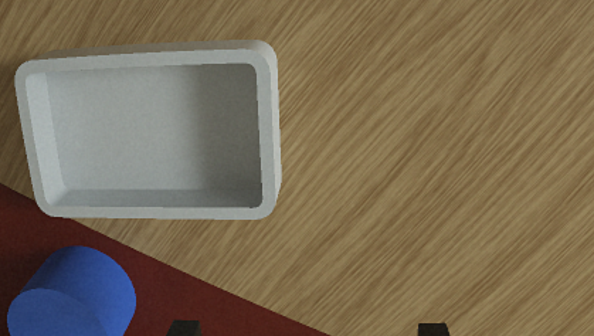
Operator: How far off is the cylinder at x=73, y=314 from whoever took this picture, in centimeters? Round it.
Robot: 24
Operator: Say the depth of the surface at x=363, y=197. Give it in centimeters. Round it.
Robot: 25
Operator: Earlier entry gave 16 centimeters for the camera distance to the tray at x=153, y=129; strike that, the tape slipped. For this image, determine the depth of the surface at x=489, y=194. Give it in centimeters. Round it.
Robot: 25
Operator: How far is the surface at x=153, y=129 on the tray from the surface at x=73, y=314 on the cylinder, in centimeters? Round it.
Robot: 8
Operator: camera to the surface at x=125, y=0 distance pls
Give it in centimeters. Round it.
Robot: 23
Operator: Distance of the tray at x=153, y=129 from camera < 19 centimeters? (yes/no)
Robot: No
